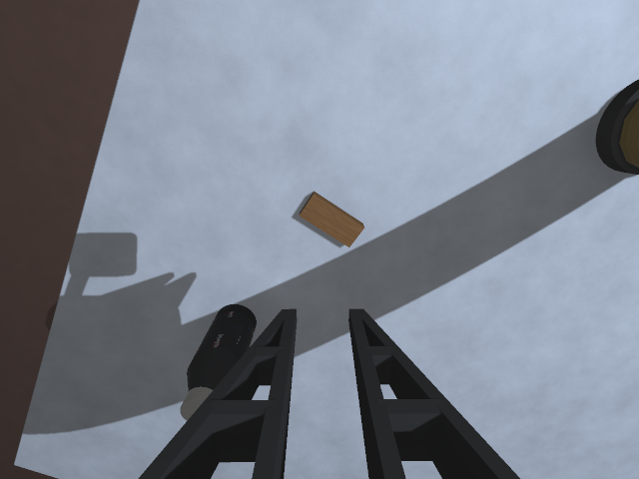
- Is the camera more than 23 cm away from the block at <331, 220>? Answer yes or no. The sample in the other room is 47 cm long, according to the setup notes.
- yes
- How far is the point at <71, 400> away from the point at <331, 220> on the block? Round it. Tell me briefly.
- I get 46 cm.
